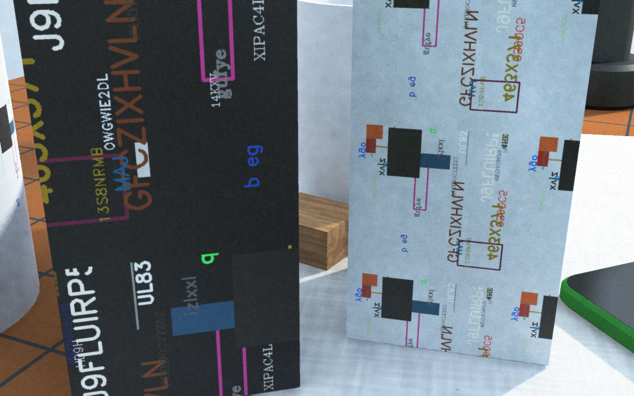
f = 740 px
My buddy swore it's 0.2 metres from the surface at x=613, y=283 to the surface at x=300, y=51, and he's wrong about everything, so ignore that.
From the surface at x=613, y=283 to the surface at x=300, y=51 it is 0.166 metres.
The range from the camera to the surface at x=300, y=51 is 0.335 metres.
